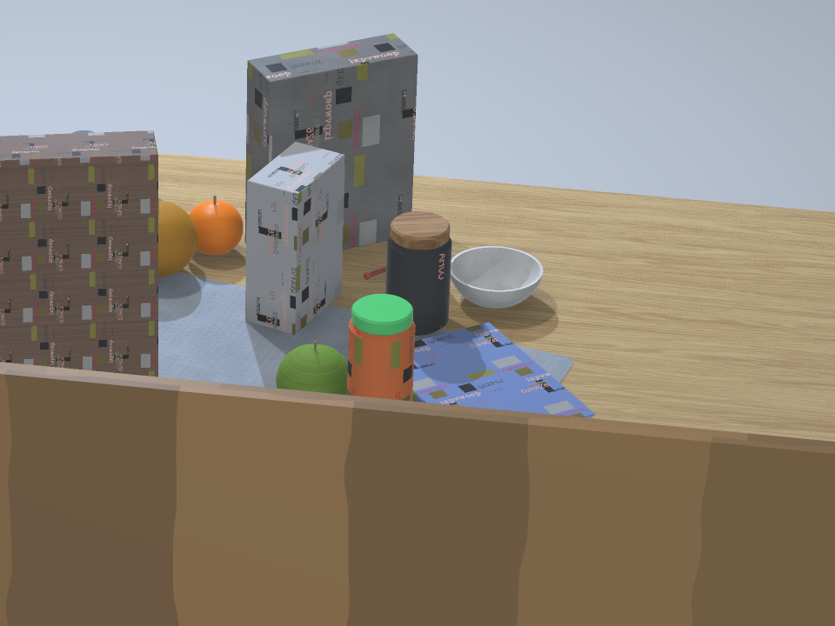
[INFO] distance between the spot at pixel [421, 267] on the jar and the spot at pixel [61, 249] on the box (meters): 0.42
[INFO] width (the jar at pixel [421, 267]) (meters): 0.06
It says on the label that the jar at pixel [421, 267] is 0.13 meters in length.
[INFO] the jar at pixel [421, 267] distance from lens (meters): 3.77
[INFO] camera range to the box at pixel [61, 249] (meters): 3.54
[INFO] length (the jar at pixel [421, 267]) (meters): 0.13
